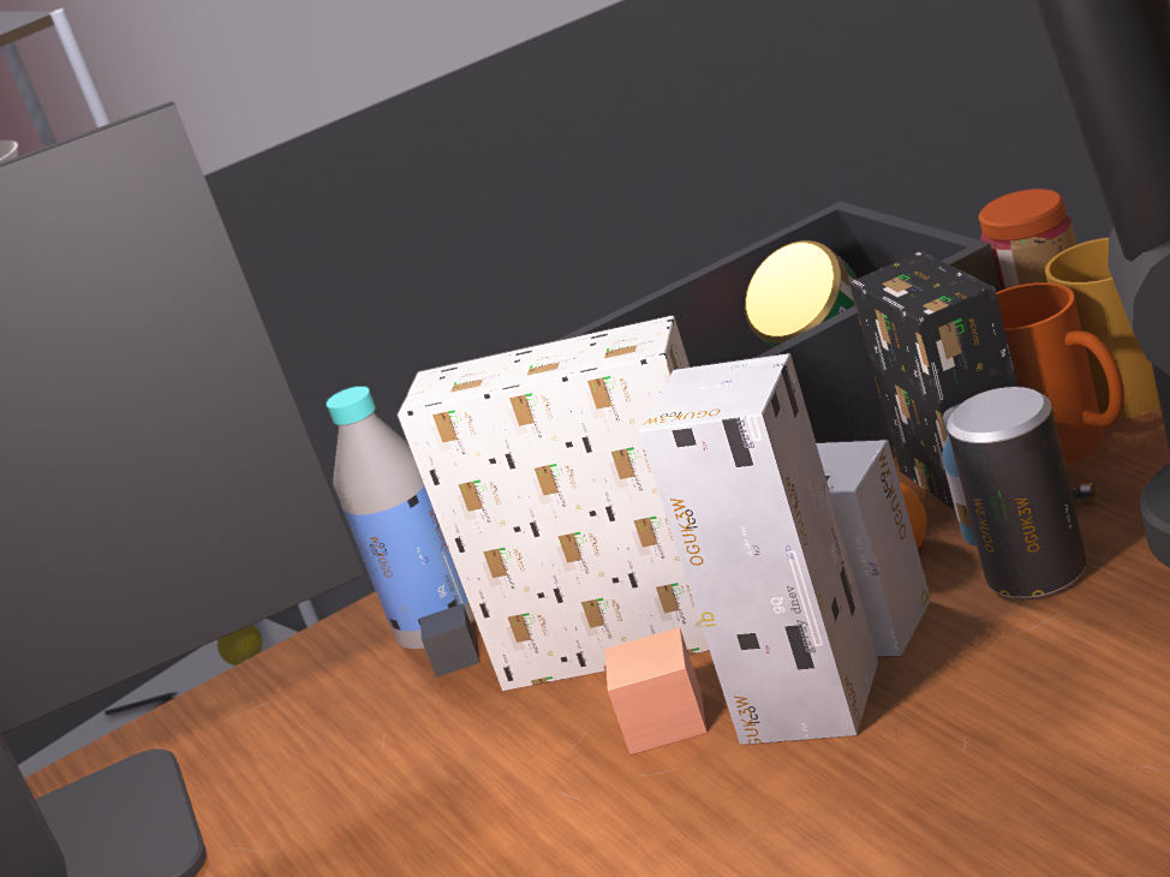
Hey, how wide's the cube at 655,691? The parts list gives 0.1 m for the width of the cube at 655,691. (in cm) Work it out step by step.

True size ~ 10.0 cm (given)
No estimate is needed, so the answer is 10.0 cm.
